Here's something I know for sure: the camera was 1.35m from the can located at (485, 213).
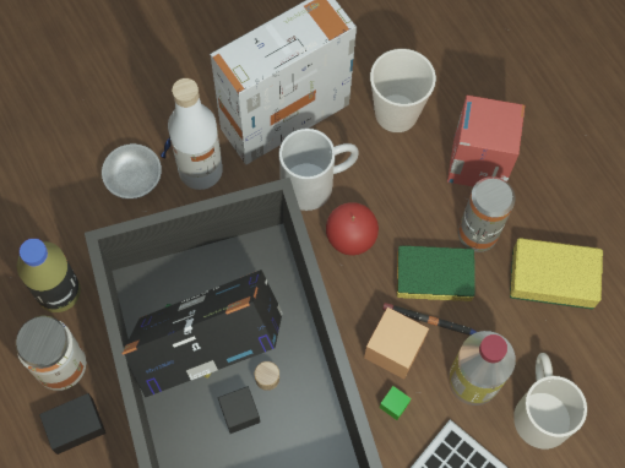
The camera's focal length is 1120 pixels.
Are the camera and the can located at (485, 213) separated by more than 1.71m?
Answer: Nope
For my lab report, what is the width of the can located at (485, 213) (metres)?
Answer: 0.05
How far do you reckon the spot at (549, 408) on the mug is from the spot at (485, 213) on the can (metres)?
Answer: 0.26
